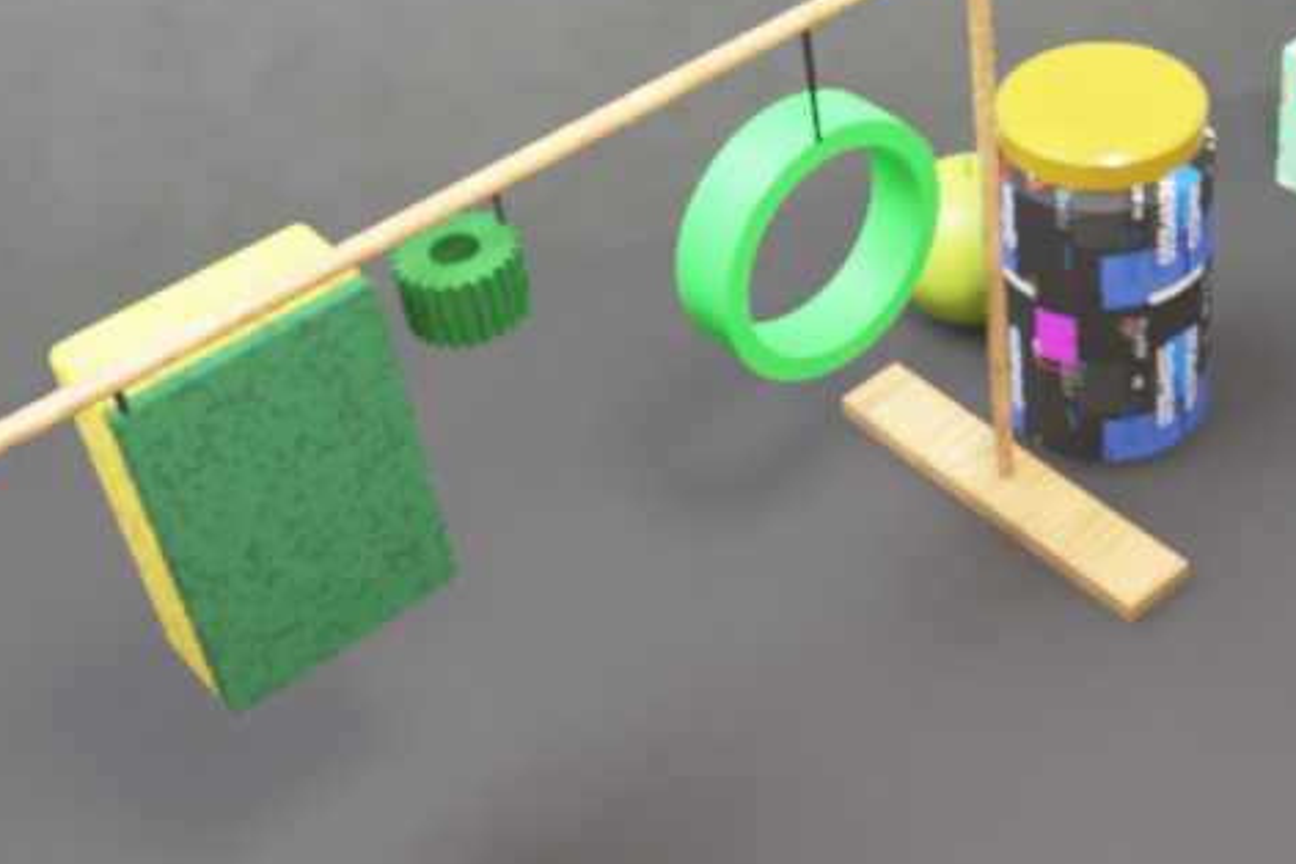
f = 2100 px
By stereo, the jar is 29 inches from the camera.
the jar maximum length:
6 inches.
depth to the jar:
29 inches.
